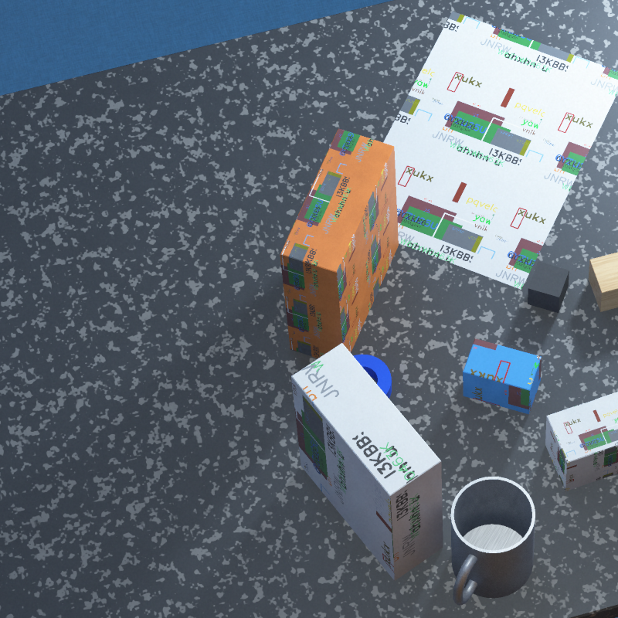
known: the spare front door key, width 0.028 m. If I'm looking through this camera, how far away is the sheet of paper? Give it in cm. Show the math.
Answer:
Actual size ≈ 21.1 cm
Opposite edges: (402, 105), (571, 187)
Size in pixels = √((571 − 402)² + (187 − 105)²) = 188 px
Focal length ≈ 3150 px
Depth = focal length × actual size ÷ size in pixels = 3150 × 21.1 ÷ 188 = 353.5 cm
